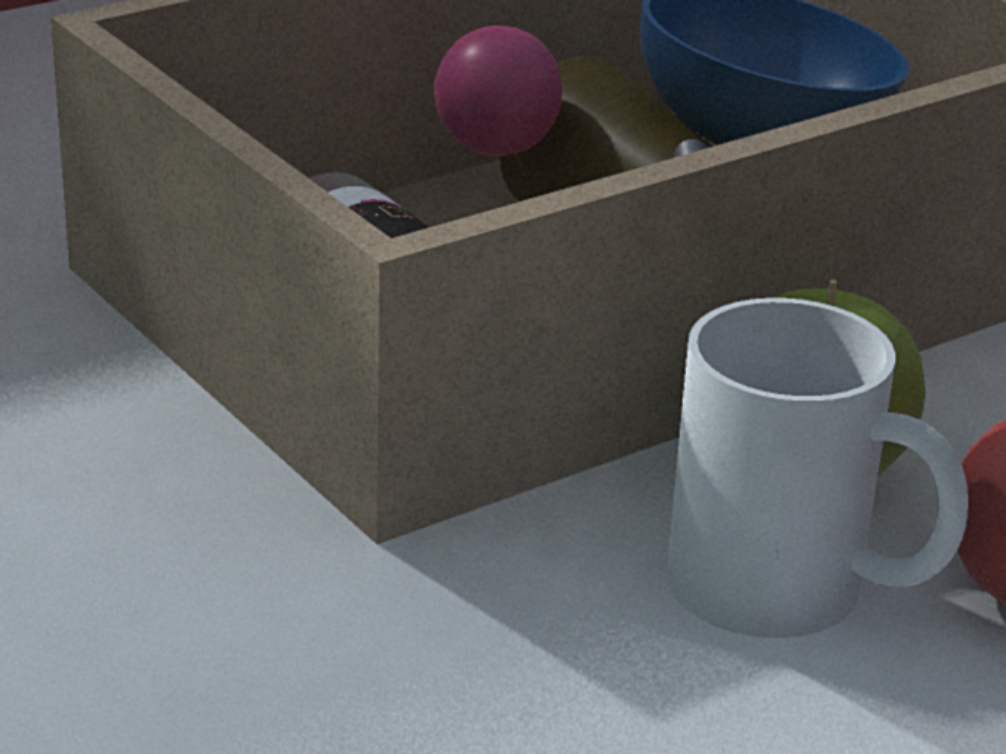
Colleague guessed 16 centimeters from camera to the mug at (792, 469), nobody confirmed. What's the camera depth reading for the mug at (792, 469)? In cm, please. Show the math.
Physical size ≈ 10.0 cm
Edge pixels: (677, 458), (965, 486)
Size in the image = √((965 - 677)² + (486 - 458)²) = 289 px
Focal length ≈ 2360 px
Distance = focal length · physical size / size in the image = 2360 · 10.0 / 289 = 81.7 cm
